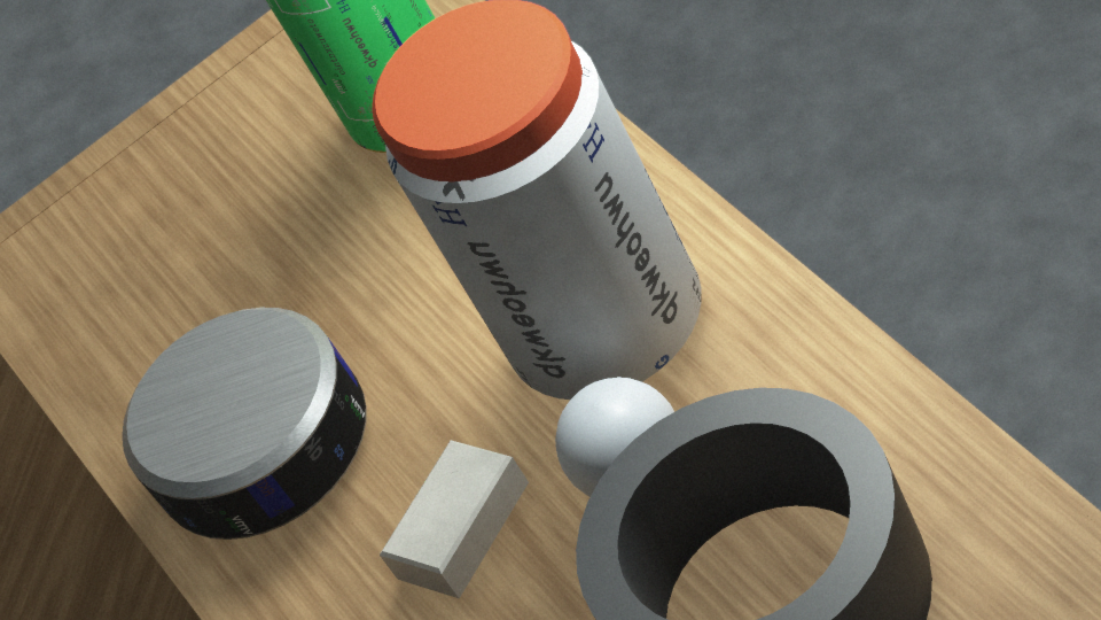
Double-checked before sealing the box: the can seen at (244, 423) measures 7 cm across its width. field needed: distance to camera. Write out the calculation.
True size ≈ 7.0 cm (as stated)
Edge pixels: (151, 493), (339, 352)
Size in the image = √((339 − 151)² + (493 − 352)²) = 235 px
Focal length ≈ 2510 px
Distance = focal length × true size ÷ size in the image = 2510 × 7.0 ÷ 235 = 74.8 cm
